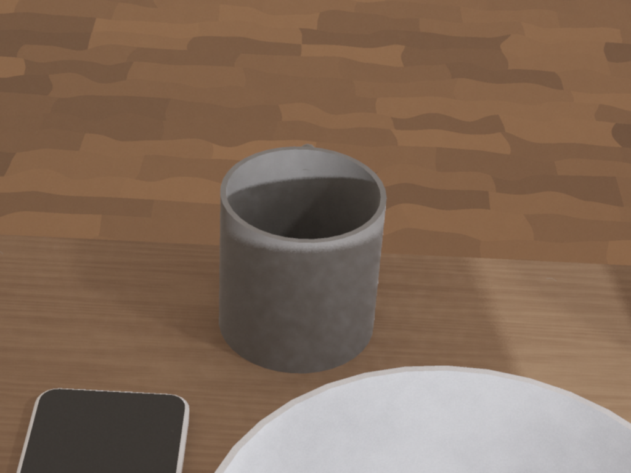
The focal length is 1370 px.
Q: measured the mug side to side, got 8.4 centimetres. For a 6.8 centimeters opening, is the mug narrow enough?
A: no
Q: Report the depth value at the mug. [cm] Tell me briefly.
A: The mug sits 69.2 centimeters from the camera.
